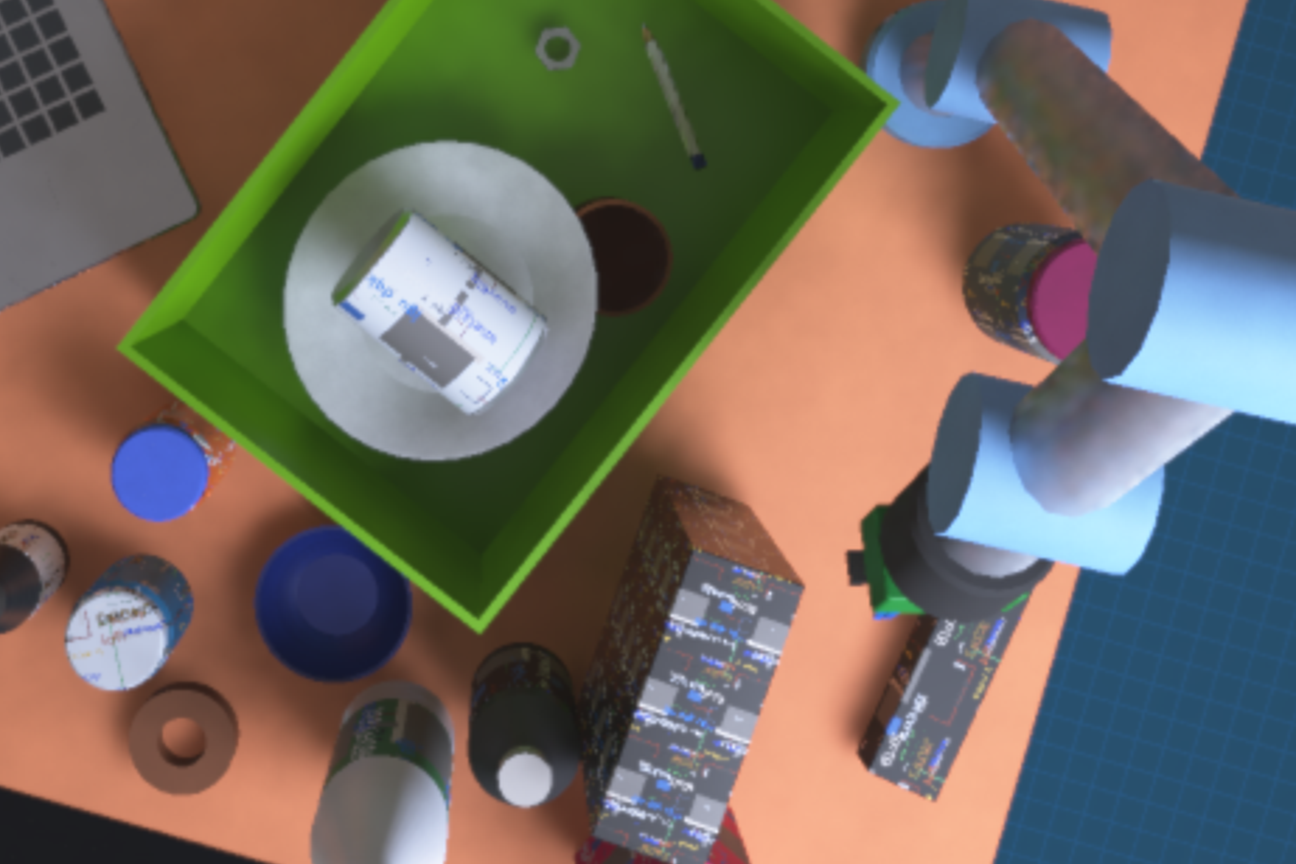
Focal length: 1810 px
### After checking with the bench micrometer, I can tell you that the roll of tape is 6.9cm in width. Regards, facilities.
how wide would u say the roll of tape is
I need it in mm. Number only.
69

